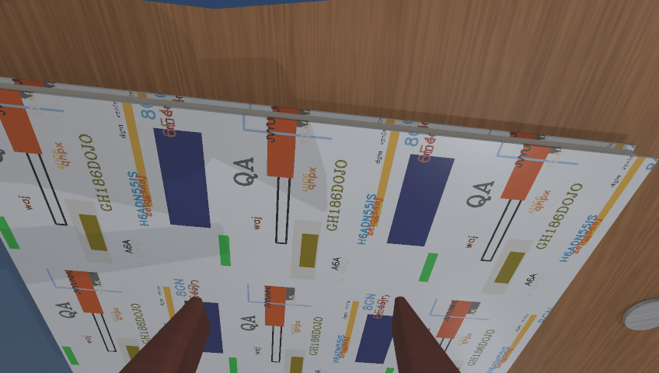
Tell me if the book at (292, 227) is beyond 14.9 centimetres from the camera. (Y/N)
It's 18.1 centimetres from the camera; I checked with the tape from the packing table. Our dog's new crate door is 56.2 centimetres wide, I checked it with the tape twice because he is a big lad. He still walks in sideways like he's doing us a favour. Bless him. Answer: Y
